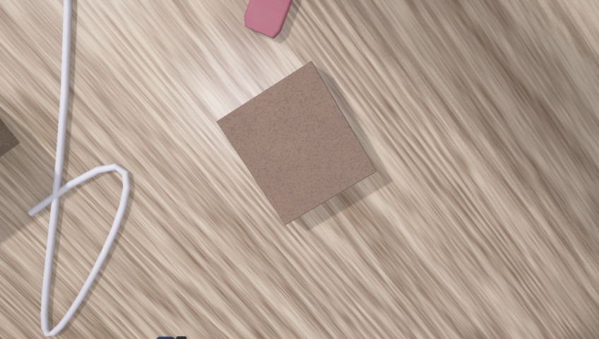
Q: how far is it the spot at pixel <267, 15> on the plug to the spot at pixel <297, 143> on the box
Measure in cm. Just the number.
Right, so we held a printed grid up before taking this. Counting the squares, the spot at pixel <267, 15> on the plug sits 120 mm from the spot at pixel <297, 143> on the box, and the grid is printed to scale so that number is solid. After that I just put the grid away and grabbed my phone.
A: 12
